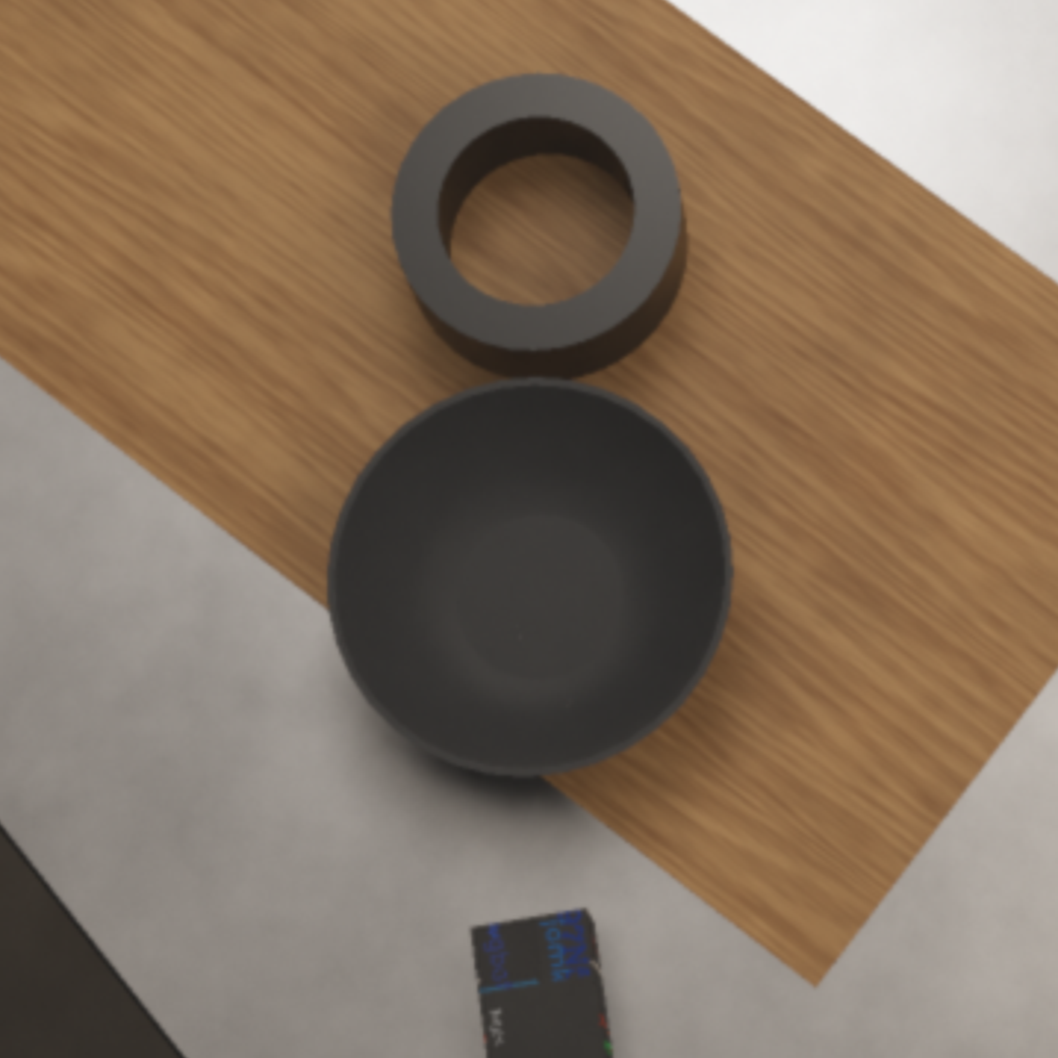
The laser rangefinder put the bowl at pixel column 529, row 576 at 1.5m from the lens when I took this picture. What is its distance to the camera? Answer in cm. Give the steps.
Distance ≈ 150.0 cm (your figure)
Answer: 150.0 cm
